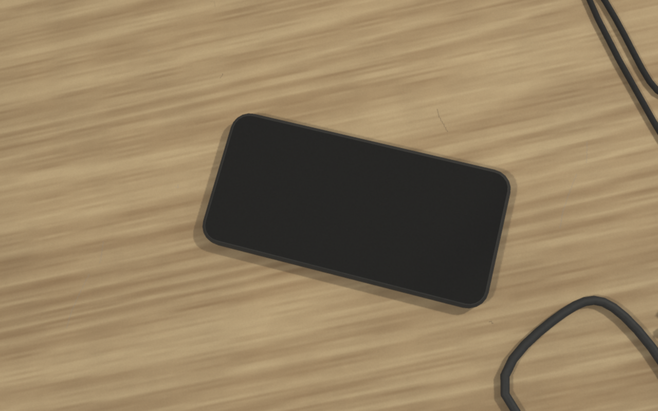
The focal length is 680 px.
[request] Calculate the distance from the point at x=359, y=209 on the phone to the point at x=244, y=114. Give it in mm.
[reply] ~84 mm.
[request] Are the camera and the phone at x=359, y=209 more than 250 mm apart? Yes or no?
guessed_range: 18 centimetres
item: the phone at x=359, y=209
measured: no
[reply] Yes.
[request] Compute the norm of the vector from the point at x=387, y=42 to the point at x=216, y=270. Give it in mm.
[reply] ~161 mm.
